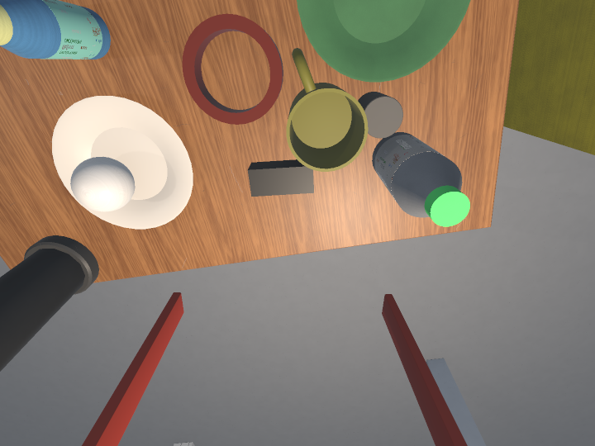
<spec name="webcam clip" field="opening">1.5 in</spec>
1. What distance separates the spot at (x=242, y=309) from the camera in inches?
62.8 in
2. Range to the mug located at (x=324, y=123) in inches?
13.9 in
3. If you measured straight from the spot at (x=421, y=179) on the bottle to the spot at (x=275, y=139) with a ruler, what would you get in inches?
7 in
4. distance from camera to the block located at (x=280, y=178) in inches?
14.1 in
